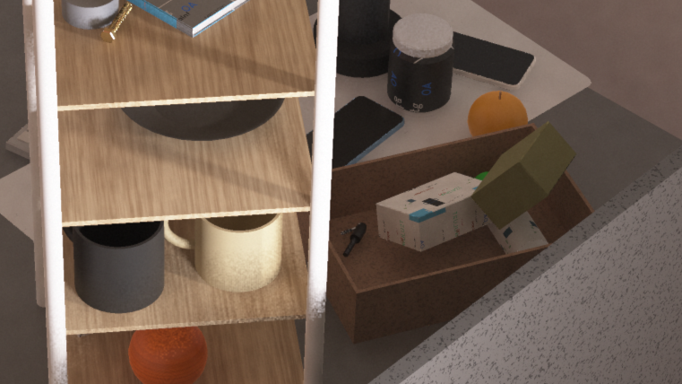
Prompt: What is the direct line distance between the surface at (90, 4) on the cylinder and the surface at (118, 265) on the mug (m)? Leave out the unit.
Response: 0.25

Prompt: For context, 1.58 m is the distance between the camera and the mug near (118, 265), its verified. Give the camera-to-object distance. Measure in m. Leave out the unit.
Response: 1.58

